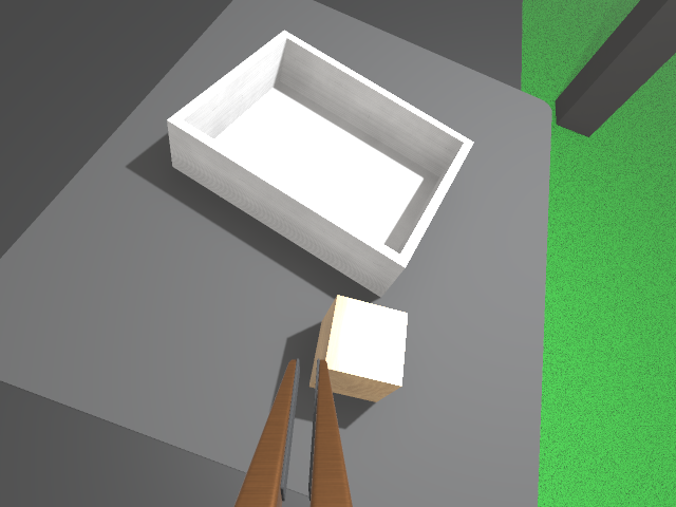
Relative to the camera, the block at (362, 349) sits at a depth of 0.269m.
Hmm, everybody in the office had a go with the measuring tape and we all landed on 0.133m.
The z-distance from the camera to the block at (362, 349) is 0.133m.
